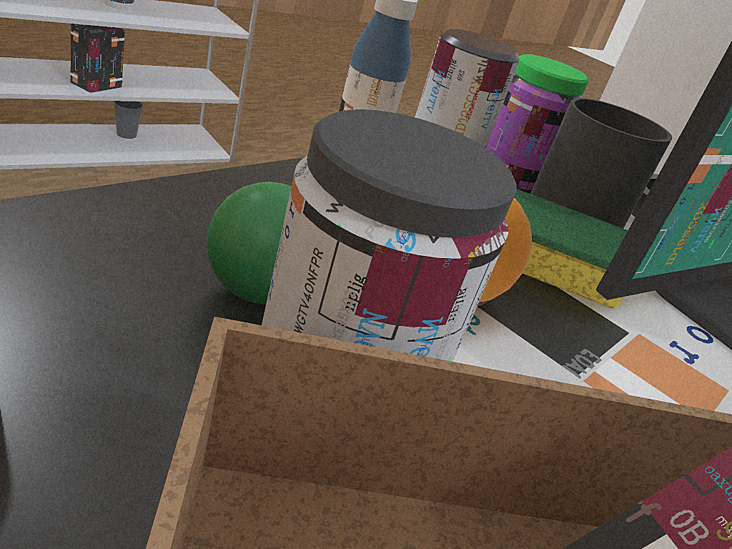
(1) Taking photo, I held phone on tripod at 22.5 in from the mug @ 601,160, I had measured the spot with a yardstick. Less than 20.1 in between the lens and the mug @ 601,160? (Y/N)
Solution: N
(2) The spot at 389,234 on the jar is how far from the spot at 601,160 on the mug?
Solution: Taking depth into account, the spot at 601,160 on the mug and the spot at 389,234 on the jar are 14.9 in apart.
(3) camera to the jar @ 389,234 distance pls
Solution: The jar @ 389,234 has a depth from the camera of 10.3 in.
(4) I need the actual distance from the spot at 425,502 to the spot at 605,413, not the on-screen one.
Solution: The segment joining the spot at 425,502 and the spot at 605,413 has a length of 3.8 in.
